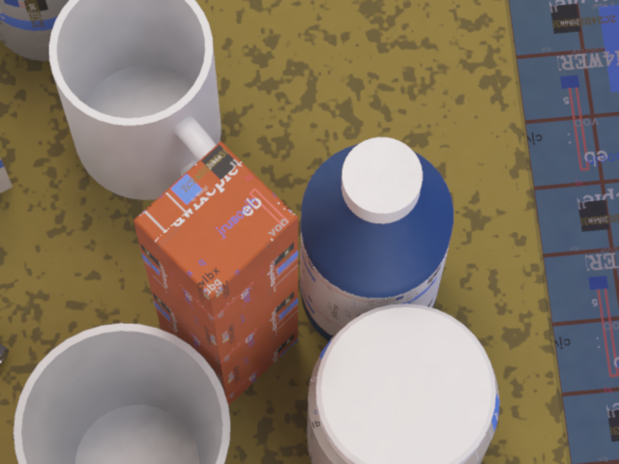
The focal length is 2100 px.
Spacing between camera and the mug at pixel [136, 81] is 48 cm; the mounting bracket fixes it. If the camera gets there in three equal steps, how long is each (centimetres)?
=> 16 cm.
